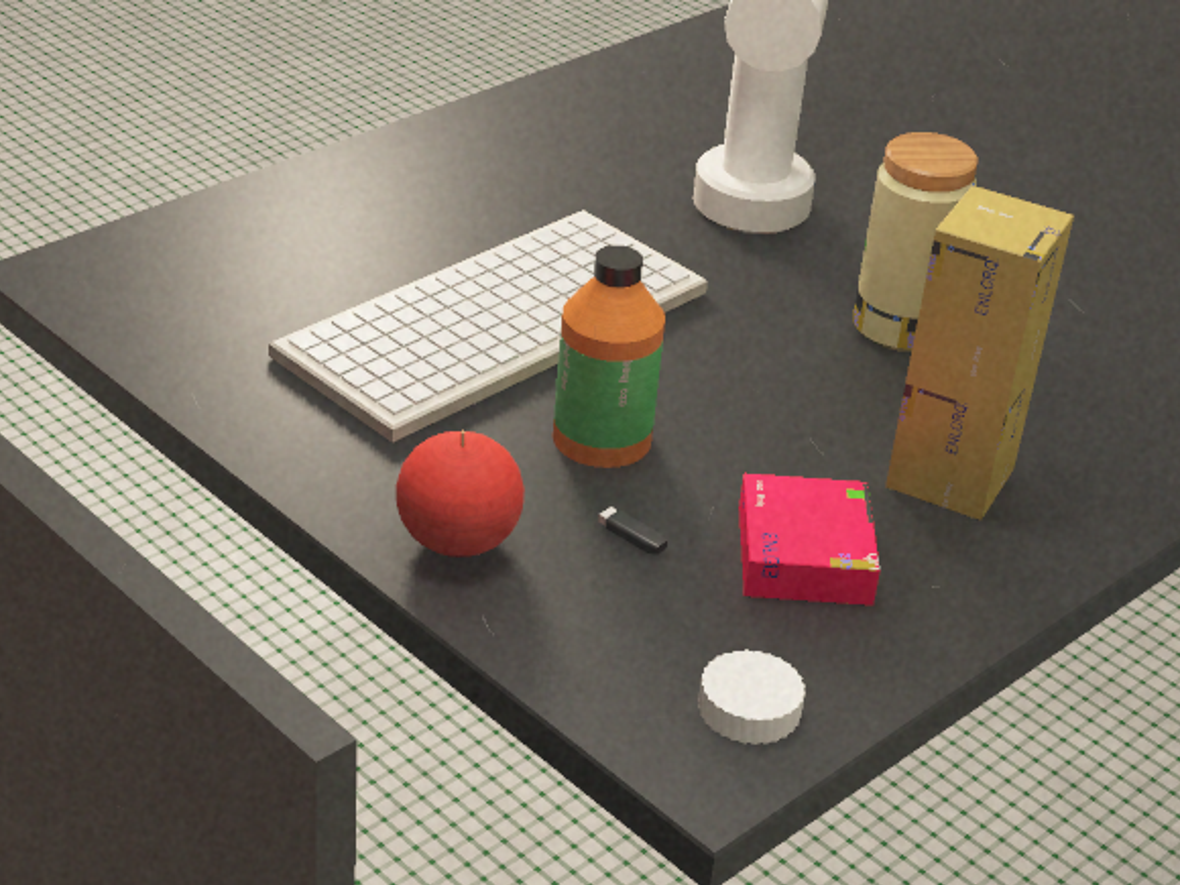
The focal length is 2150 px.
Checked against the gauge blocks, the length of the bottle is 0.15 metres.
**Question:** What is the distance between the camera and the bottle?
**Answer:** 1.37 metres

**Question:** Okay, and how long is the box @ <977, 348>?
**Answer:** 0.2 metres

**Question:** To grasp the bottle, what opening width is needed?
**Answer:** 0.06 metres

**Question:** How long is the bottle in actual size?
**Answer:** 0.15 metres

